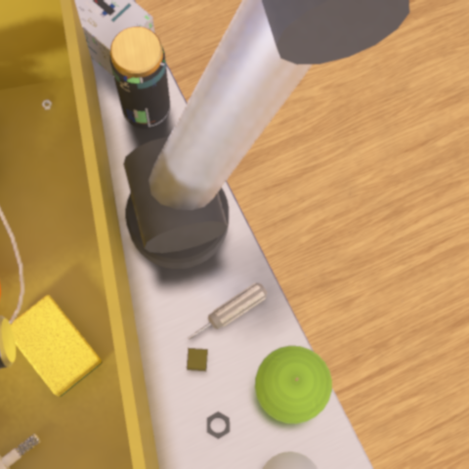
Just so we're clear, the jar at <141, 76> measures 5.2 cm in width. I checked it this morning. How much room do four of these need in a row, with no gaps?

20.8 cm.

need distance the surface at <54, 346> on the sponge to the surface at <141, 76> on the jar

About 28.3 cm.

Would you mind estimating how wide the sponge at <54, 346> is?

About 5.6 cm.

